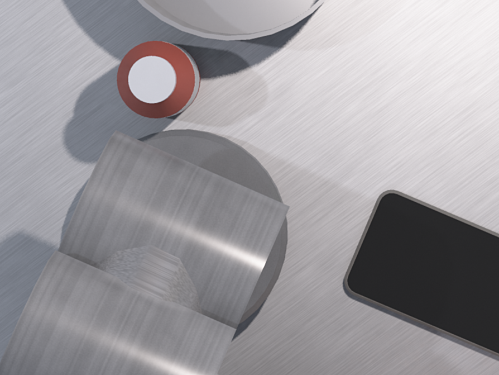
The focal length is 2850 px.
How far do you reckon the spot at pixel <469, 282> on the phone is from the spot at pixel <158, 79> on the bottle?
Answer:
Roughly 0.27 m in a straight line.
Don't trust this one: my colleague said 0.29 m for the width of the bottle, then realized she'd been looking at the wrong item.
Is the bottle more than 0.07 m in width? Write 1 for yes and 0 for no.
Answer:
0
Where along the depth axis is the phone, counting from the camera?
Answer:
Its depth is about 1.93 m.
